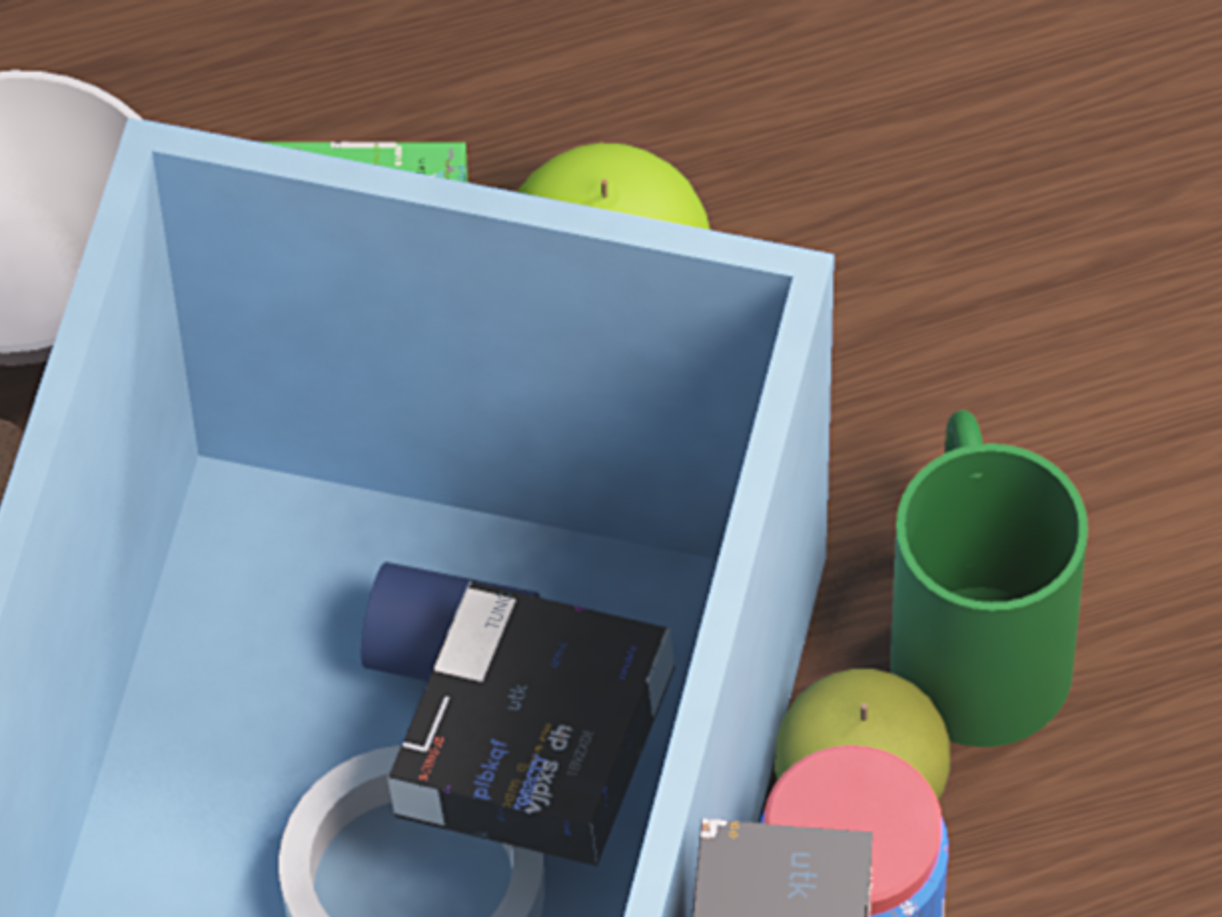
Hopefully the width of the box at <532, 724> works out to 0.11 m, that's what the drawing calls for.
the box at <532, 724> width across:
0.08 m.
